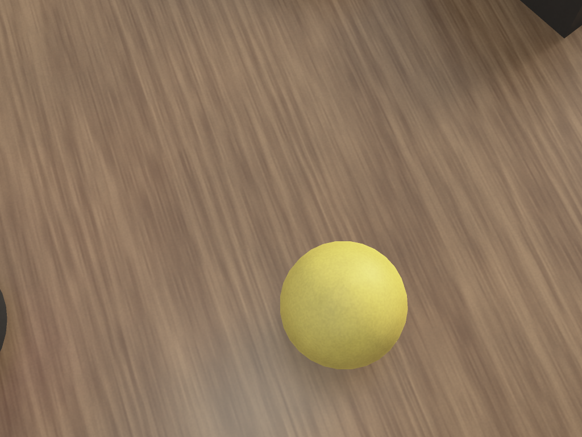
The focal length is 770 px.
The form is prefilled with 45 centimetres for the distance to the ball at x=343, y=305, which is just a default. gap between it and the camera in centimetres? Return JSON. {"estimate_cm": 22.1}
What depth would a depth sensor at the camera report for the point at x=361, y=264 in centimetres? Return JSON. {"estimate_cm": 22.7}
